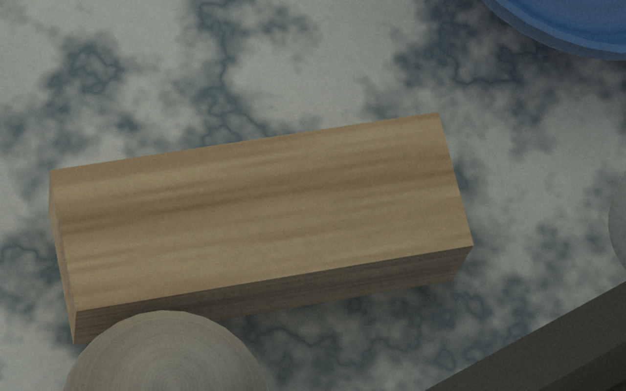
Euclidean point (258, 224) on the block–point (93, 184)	5.5 cm
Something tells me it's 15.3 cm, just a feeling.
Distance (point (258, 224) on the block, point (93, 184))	5.5 cm
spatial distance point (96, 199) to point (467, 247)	12.3 cm
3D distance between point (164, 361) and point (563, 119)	19.9 cm
